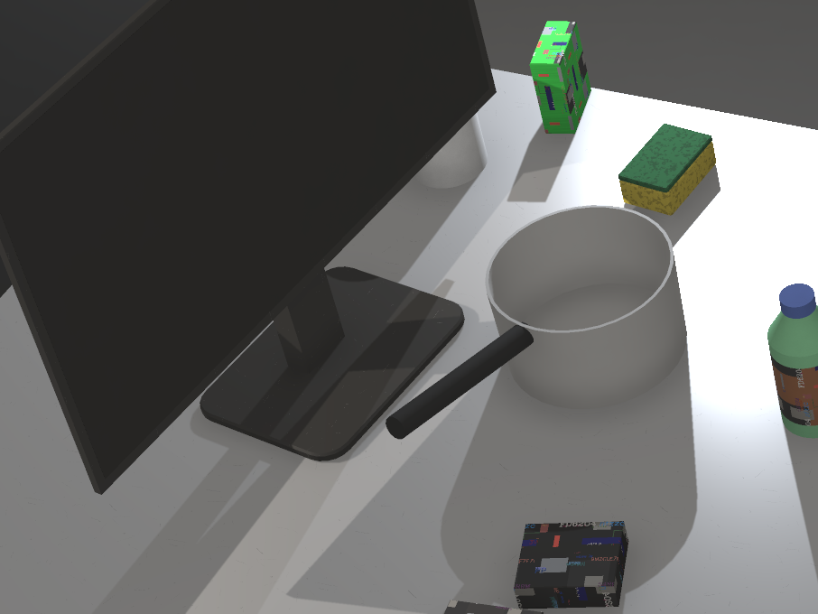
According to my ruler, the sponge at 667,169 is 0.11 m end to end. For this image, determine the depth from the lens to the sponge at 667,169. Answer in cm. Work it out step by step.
Actual size ≈ 11.0 cm (given)
Edges: (636, 205), (698, 132)
Size in pixels = sqrt((698 - 636)^2 + (205 - 132)^2) = 96 px
Focal length ≈ 2950 px
Distance from the camera = focal length * actual size / size in pixels = 2950 * 11.0 / 96 = 338.0 cm
